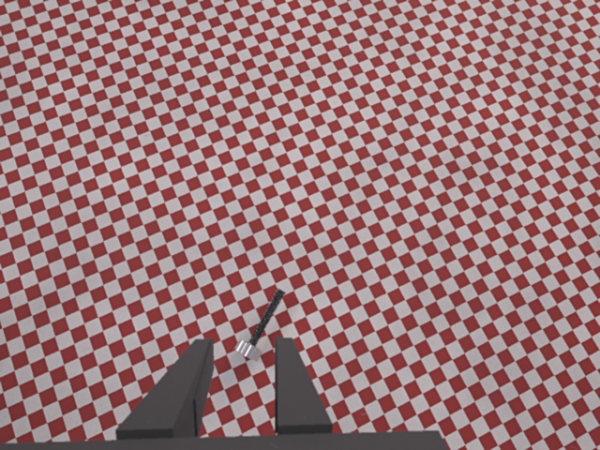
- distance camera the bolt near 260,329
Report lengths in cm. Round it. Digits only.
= 23
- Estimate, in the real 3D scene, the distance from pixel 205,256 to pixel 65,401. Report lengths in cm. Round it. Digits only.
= 11
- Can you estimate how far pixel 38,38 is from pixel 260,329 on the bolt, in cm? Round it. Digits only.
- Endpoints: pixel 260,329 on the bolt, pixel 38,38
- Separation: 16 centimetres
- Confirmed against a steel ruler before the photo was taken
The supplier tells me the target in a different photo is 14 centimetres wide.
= 16
